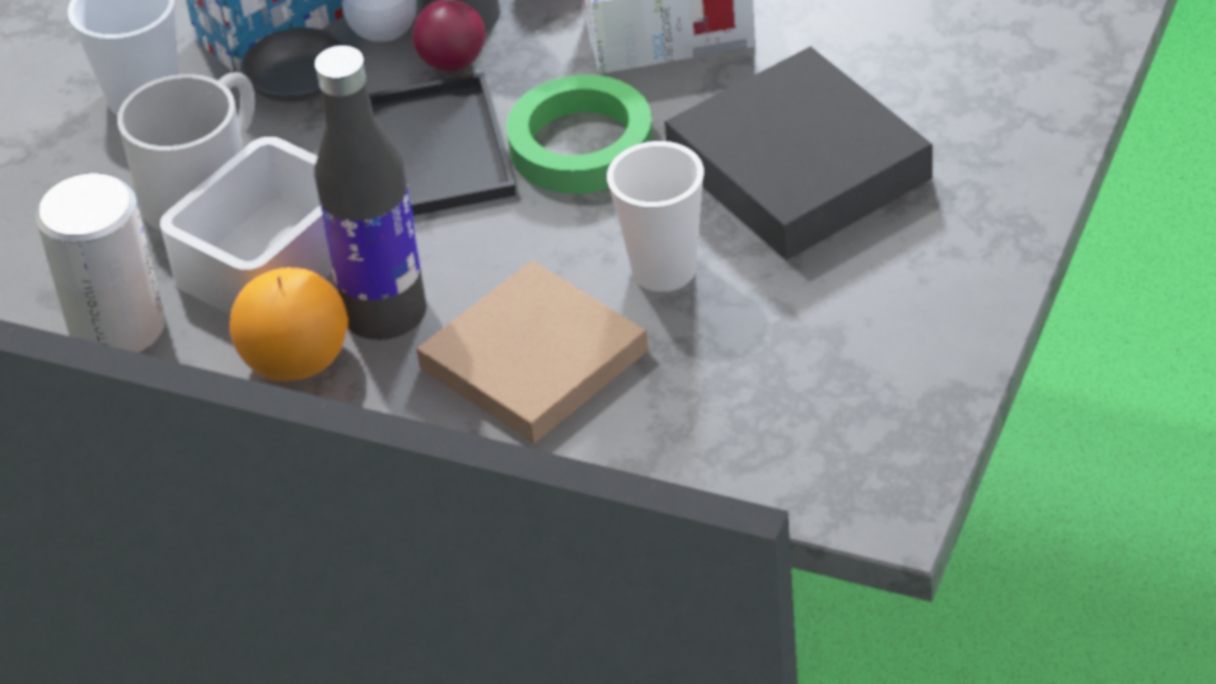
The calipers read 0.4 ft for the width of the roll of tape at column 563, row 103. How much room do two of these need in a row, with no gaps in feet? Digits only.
0.8

